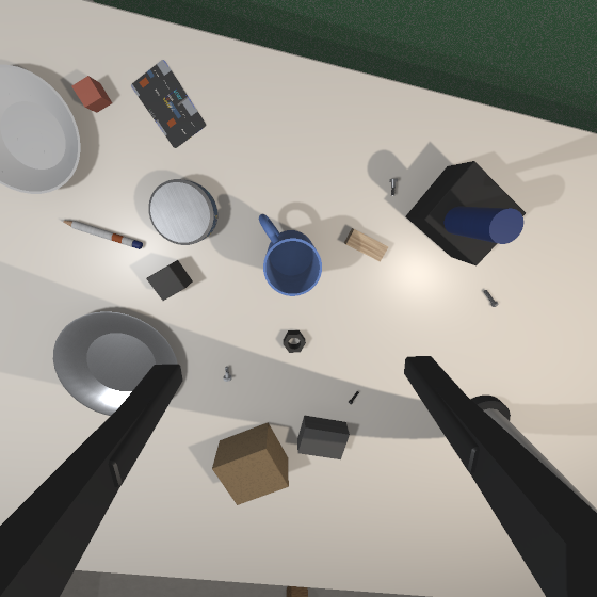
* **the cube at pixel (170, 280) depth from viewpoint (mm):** 419
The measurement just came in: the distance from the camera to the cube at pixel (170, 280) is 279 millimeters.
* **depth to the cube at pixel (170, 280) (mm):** 279
